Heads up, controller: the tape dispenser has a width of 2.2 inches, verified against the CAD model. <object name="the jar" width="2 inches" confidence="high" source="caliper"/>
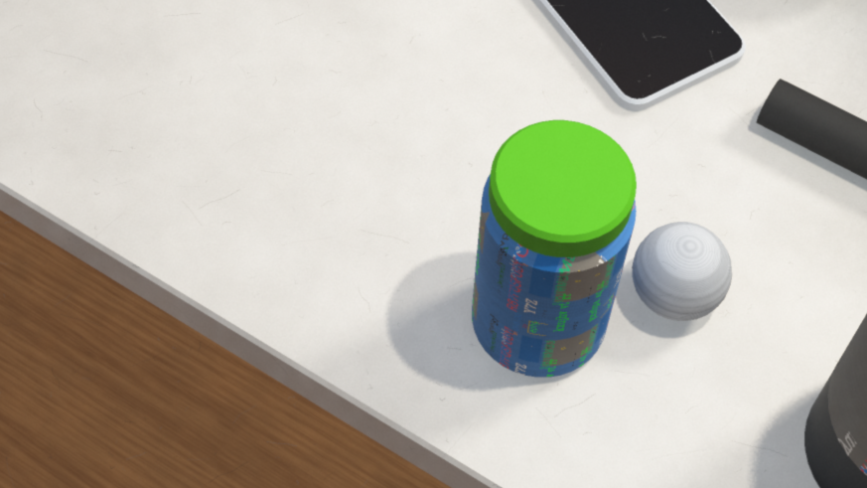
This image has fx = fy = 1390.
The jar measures 2 inches across.
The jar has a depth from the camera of 18 inches.
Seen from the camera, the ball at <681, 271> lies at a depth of 21 inches.
